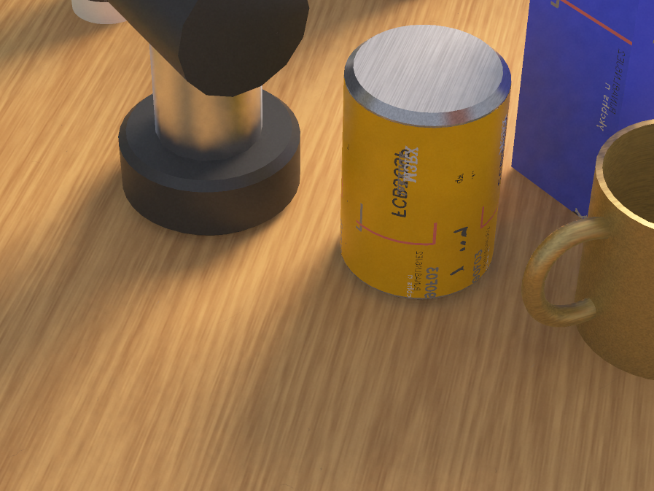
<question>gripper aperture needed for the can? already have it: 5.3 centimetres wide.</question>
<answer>5.3 centimetres</answer>
